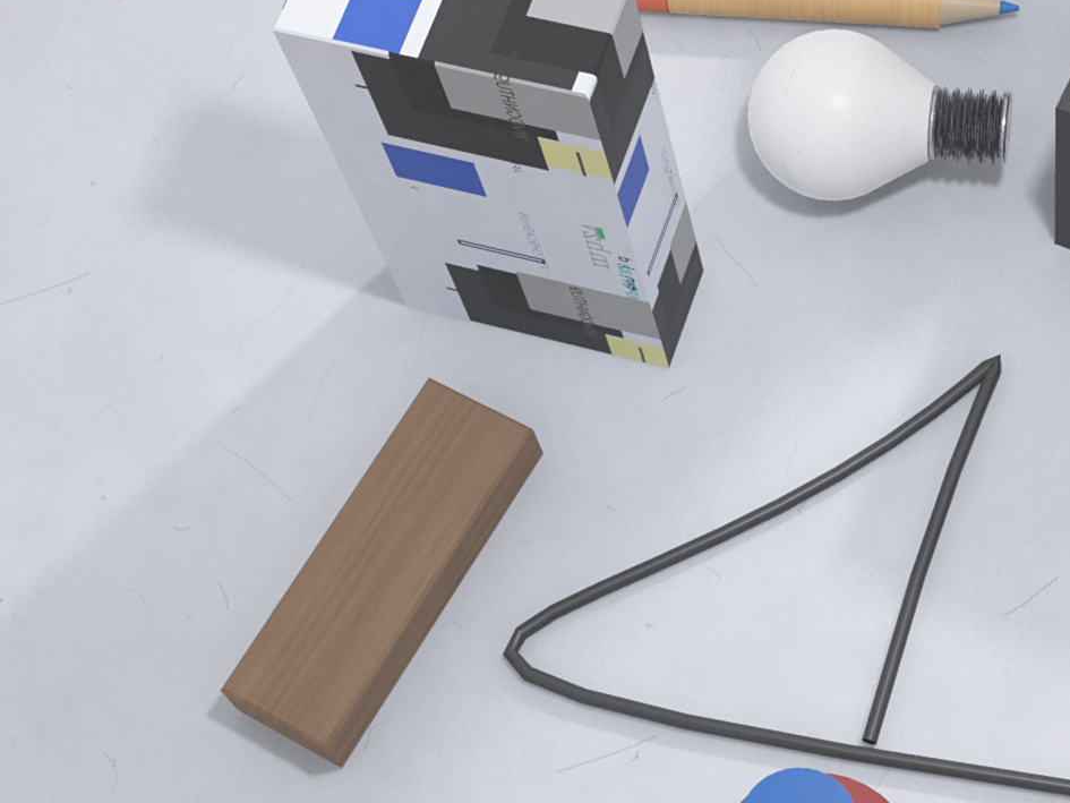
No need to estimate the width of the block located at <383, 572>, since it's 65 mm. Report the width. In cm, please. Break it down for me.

True size ≈ 6.5 cm (from the question)
So the width is 6.5 cm.
